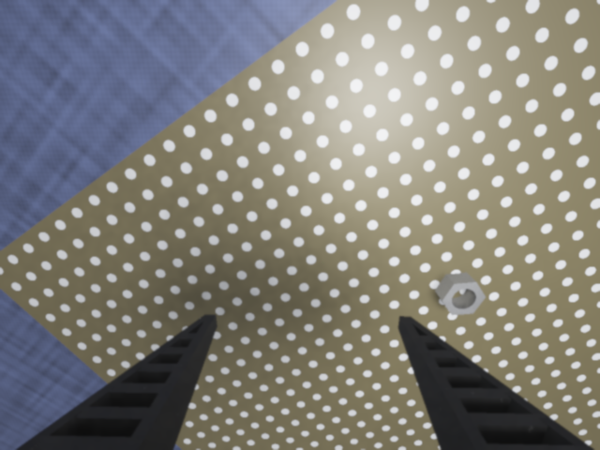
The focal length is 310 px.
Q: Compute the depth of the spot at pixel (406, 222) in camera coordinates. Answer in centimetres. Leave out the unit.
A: 15.9
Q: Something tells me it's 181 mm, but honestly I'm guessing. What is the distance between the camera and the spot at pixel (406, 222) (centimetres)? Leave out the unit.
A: 15.9
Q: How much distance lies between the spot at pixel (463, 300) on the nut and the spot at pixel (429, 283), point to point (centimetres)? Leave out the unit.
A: 2
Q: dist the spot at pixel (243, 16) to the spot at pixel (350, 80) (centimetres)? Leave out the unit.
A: 5.1
